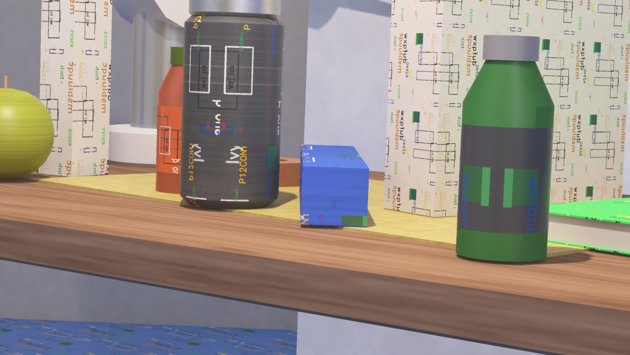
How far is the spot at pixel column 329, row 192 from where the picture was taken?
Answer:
Maybe 804mm.
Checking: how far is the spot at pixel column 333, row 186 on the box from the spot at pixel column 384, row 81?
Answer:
I'd say 745mm.
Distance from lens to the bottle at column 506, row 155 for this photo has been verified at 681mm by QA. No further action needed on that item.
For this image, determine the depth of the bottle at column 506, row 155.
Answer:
The depth is 681mm.
